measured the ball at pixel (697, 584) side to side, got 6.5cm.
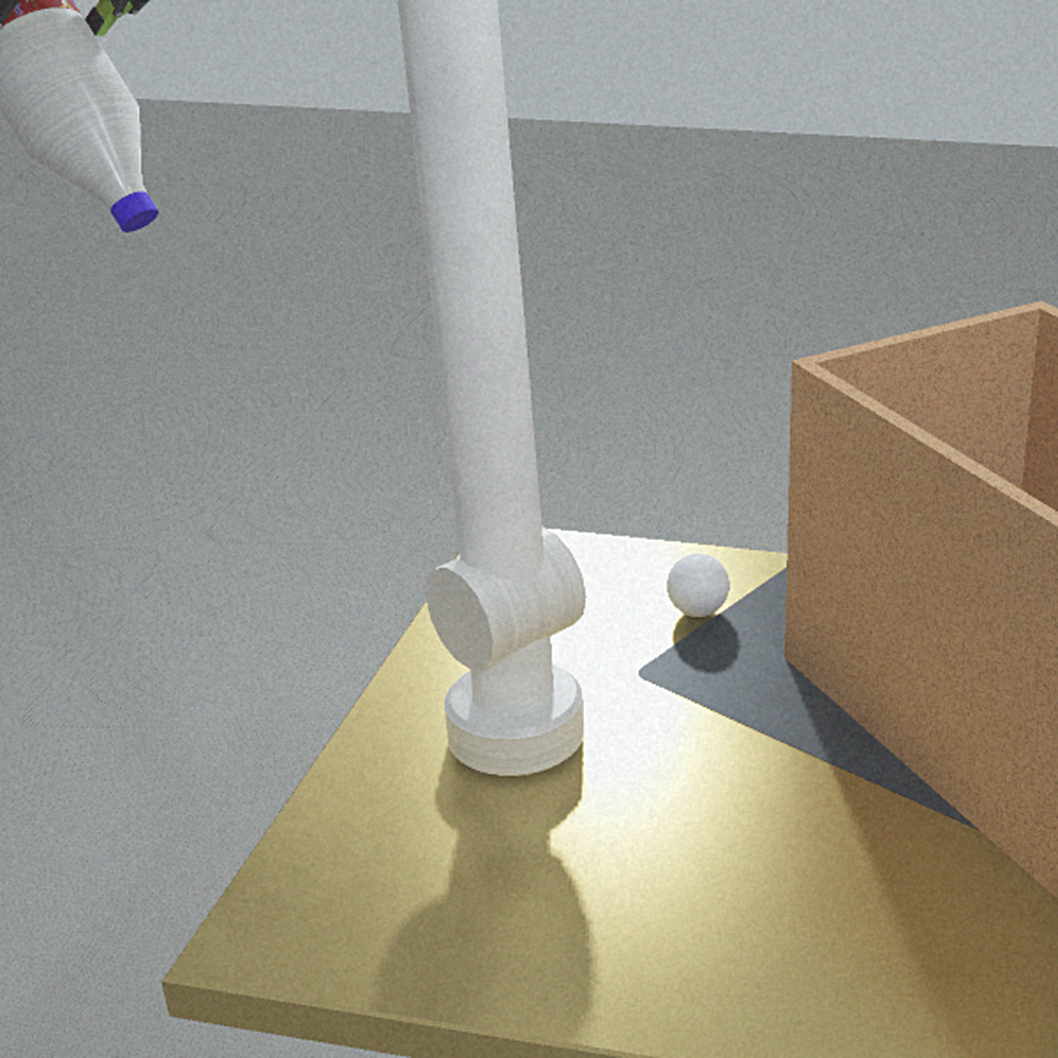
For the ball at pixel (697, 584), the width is 6.5cm.
